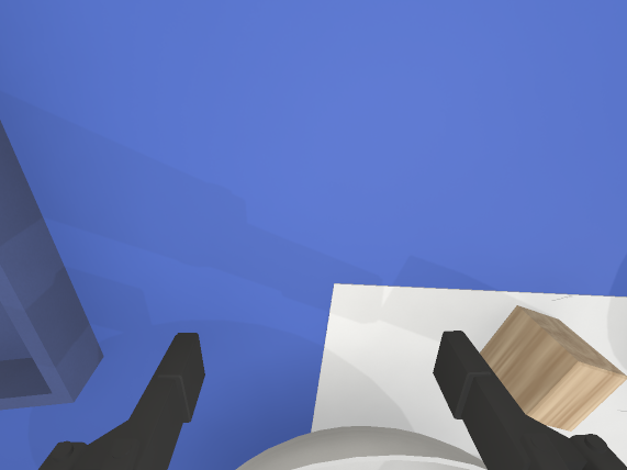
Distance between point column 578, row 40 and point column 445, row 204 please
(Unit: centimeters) 6.4
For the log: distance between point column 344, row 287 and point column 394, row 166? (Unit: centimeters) 5.3
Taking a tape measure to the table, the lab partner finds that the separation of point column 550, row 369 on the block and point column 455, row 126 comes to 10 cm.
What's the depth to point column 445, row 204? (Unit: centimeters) 13.1
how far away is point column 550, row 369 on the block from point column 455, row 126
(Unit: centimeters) 10
